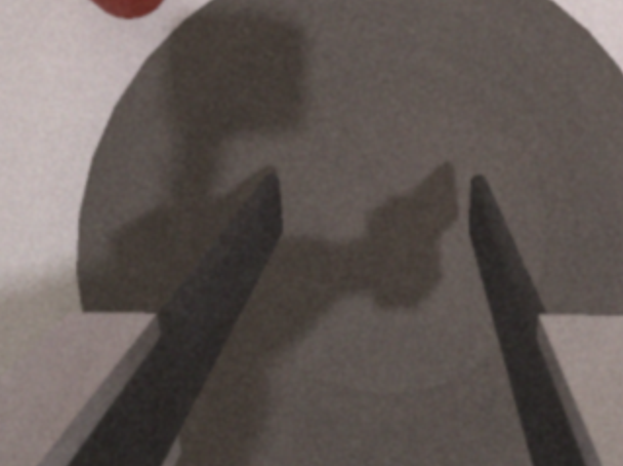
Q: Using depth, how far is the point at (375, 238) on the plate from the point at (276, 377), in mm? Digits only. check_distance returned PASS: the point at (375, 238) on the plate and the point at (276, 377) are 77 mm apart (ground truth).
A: 77
